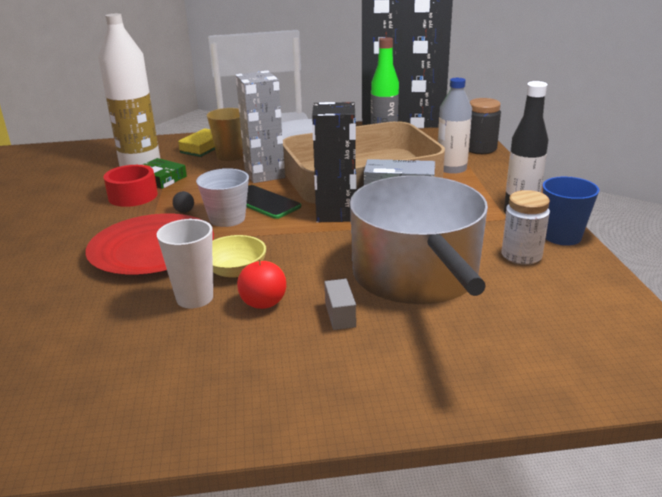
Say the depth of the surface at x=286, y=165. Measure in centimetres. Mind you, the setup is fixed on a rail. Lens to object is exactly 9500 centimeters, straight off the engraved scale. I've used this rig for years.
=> That 9500 centimeters doesn't fit this picture. I'd estimate 134.6 centimeters.
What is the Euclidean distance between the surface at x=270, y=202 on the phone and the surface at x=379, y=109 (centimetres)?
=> 38.3 centimeters
